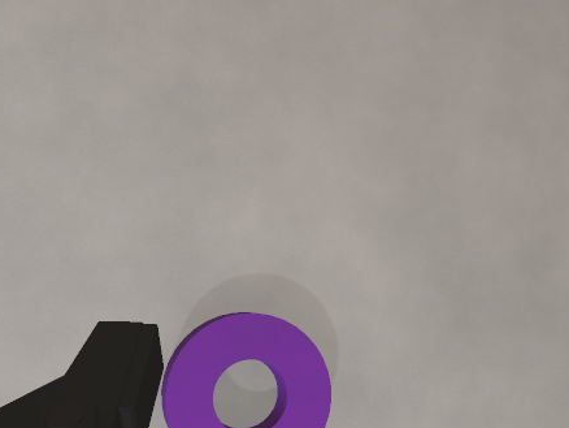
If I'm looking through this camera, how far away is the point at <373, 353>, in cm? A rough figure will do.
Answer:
38 cm
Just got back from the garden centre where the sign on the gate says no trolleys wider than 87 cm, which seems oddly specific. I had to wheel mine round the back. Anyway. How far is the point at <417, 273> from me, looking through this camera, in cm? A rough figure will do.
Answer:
39 cm
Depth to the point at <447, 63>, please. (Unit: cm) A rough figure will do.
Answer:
41 cm
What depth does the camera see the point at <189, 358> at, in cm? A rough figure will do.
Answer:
35 cm
